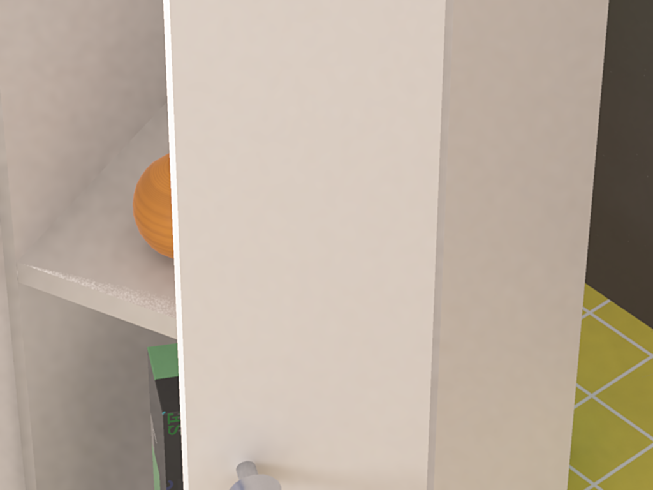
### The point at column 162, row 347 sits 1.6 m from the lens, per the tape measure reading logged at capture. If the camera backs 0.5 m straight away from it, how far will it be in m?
2.1

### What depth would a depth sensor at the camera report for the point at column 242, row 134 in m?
1.26

